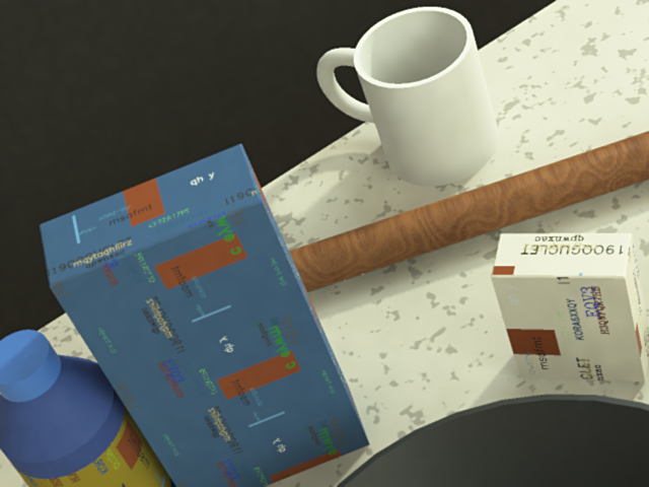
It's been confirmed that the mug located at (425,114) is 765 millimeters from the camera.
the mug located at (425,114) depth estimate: 765 millimeters.
